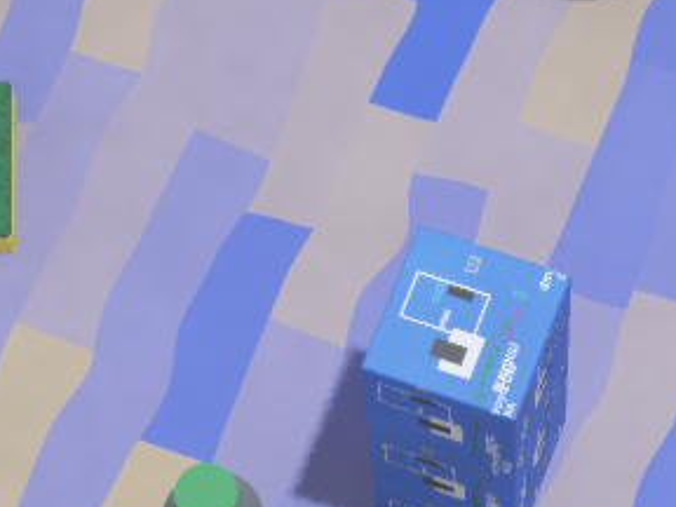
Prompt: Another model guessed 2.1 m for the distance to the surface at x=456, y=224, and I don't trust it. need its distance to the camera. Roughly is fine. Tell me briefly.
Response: 1.8 m.

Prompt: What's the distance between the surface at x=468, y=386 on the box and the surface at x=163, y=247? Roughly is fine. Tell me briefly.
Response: Just about 0.3 m.

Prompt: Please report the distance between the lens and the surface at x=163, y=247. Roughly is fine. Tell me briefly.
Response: Approximately 1.8 m.

